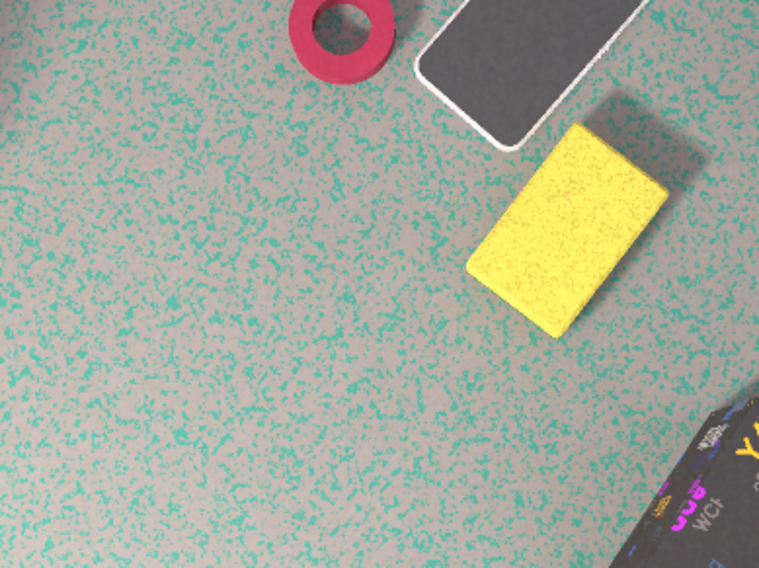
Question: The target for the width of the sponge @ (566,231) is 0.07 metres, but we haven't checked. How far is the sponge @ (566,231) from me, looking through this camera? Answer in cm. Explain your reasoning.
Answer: Real span ≈ 6.4 cm
Edges: (519, 194), (613, 266)
Span in the image = √((613 − 519)² + (266 − 194)²) = 118 px
Focal length ≈ 2250 px
Distance from the camera = focal length × real span / span in the image = 2250 × 6.4 / 118 = 122.0 cm
